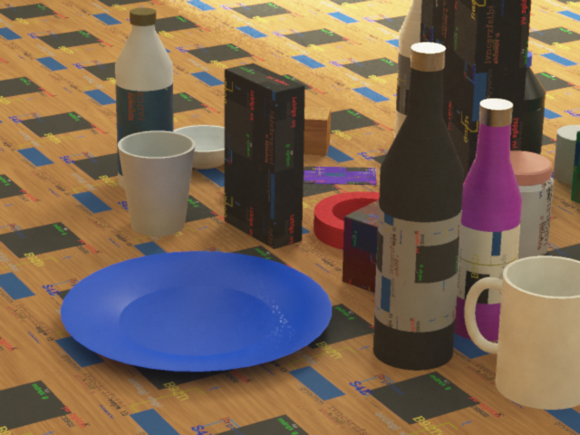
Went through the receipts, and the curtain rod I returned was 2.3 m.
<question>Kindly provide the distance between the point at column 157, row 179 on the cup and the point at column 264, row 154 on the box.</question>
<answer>0.12 m</answer>
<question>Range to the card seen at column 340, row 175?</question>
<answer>2.02 m</answer>
